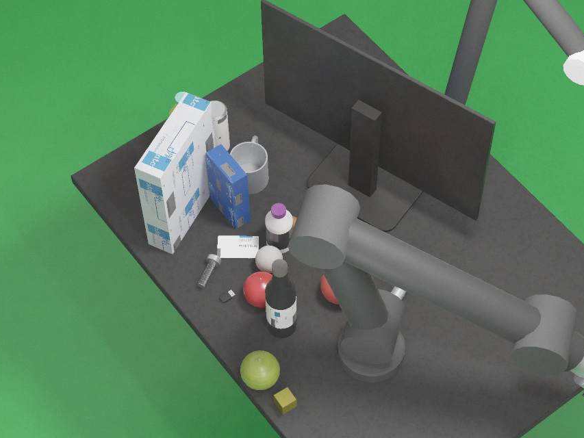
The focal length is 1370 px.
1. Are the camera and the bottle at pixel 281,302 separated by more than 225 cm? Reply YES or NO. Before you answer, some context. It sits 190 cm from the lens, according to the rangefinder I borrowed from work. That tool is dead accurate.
NO.
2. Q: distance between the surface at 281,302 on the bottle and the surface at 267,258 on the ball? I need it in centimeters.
Around 13 cm.
